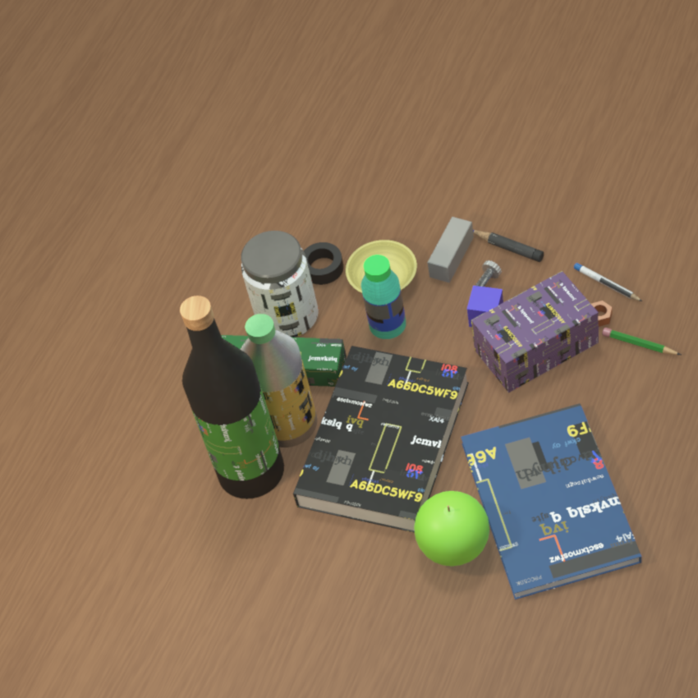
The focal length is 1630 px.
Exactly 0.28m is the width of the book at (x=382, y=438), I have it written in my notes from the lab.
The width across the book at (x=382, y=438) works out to 0.28m.
